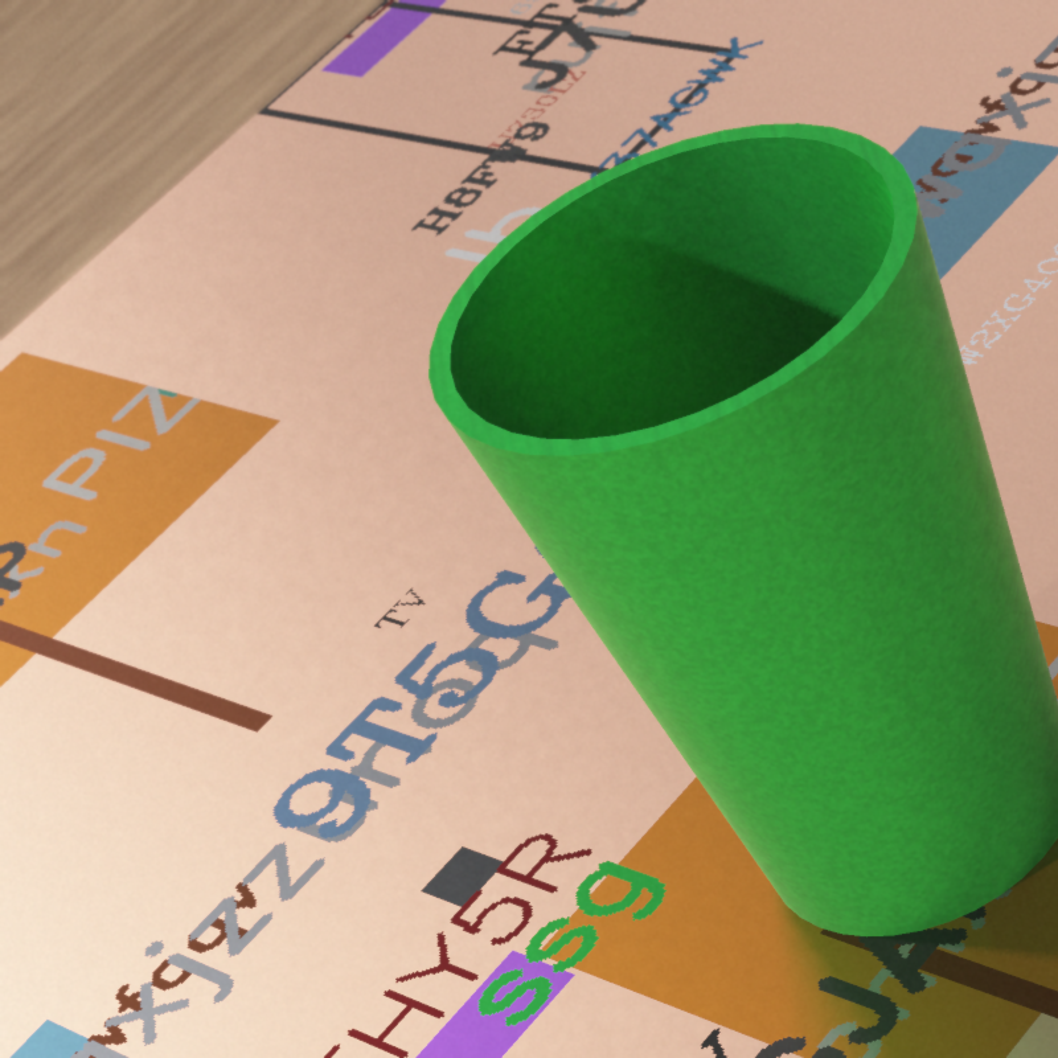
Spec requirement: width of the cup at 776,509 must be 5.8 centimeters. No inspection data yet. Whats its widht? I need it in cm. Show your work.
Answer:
Distance ~ 47.0 cm
Opposite edges: (615, 660), (975, 409)
Size in pixels = sqrt((975 - 615)**2 + (660 - 409)**2) = 439 px
Focal length ~ 3620 px
Actual size = distance * size in pixels / focal length = 47.0 * 439 / 3620 = 5.7 cm
